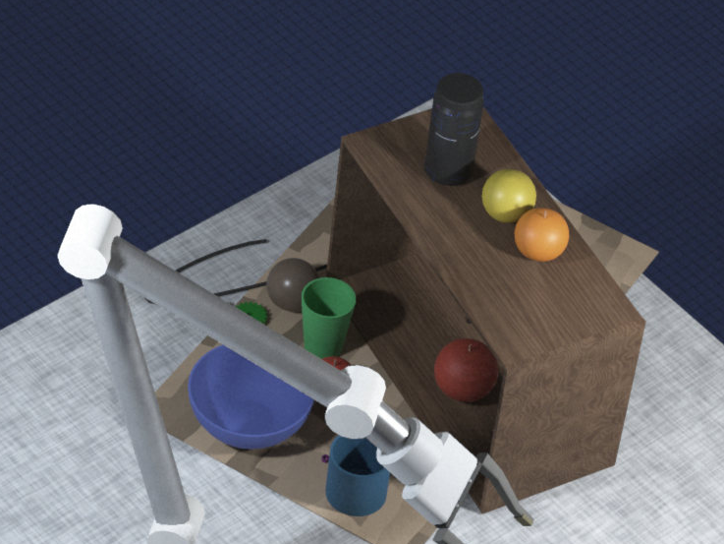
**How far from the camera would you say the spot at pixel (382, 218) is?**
about 4.35 meters

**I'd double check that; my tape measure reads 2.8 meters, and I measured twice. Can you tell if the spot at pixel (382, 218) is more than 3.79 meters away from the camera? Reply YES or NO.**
NO

